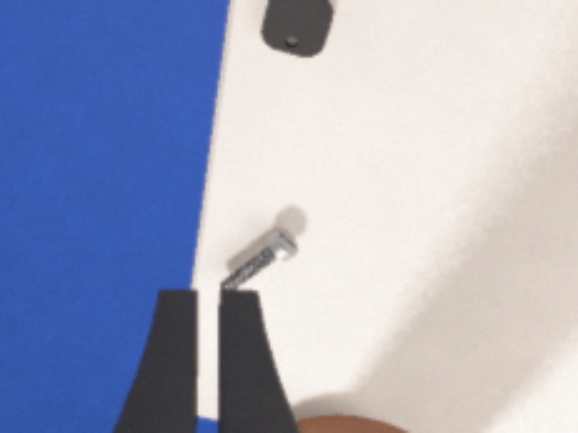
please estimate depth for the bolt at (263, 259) In camera coordinates, the bolt at (263, 259) has a depth of 14.5 inches.
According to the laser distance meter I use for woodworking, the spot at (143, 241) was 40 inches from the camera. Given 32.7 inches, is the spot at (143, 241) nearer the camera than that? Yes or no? No
